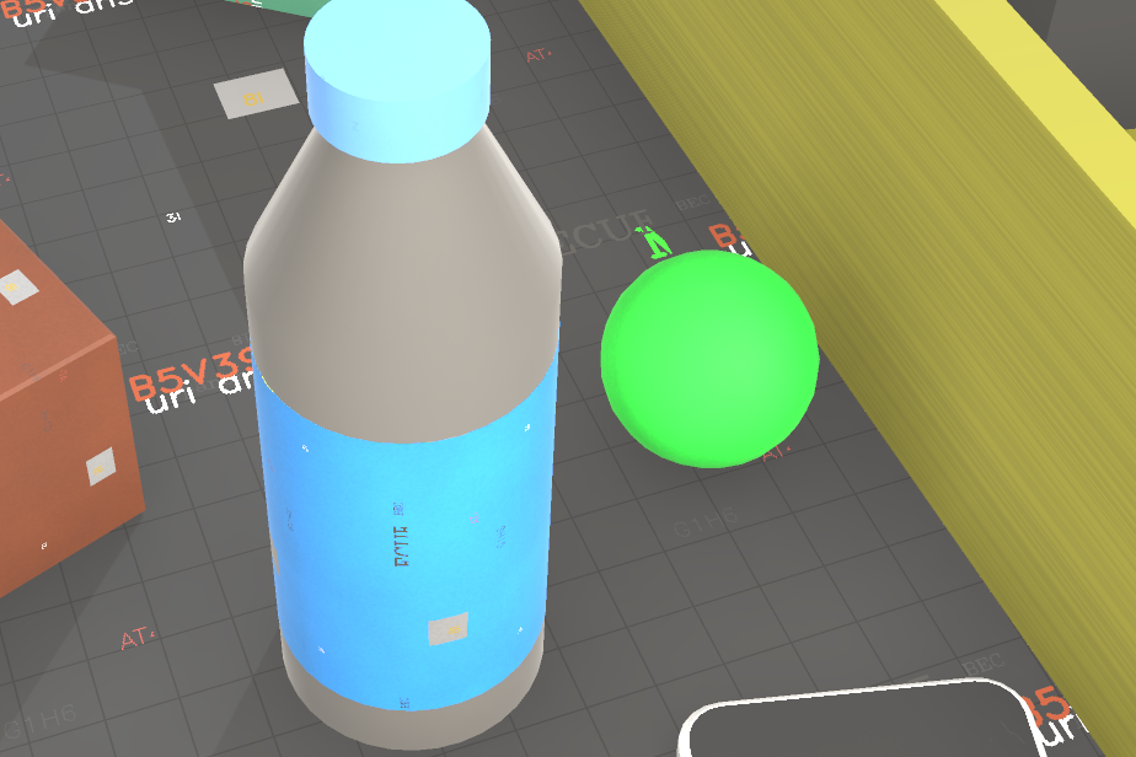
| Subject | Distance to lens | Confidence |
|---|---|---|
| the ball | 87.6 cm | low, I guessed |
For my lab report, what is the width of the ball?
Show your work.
Distance ≈ 47.7 cm
Edge pixels: (633, 282), (786, 435)
Size in pixels = sqrt((786 - 633)^2 + (435 - 282)^2) = 216 px
Focal length ≈ 2150 px
Actual size = distance * size in pixels / focal length = 47.7 * 216 / 2150 = 4.8 cm
